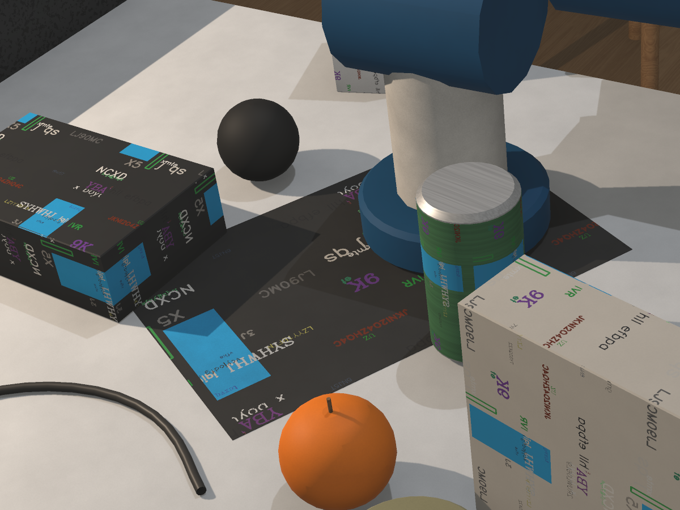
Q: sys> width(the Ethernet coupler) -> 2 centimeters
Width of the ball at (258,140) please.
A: 6 centimeters
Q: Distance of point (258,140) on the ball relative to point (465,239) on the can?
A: 28 centimeters
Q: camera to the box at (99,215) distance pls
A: 99 centimeters
